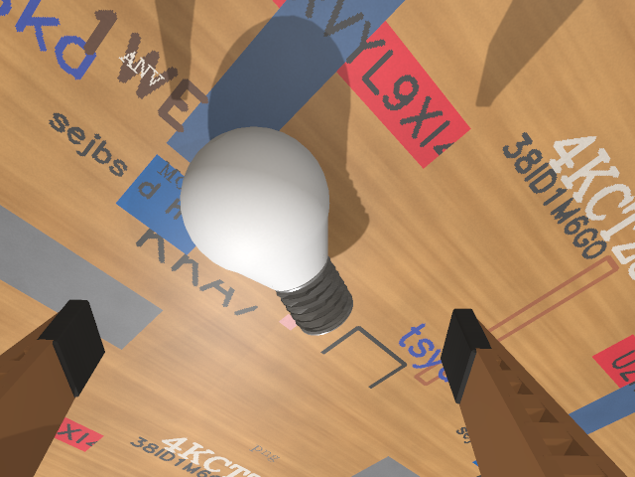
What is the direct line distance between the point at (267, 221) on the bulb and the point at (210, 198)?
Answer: The 3D distance between the point at (267, 221) on the bulb and the point at (210, 198) comes to 18 mm.
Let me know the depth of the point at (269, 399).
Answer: The range from the camera to the point at (269, 399) is 234 mm.
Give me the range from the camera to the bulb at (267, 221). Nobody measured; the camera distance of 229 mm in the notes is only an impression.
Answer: Seen from the camera, the bulb at (267, 221) lies at a depth of 119 mm.
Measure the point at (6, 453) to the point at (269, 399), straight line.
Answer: The straight-line distance between the point at (6, 453) and the point at (269, 399) is 164 mm.
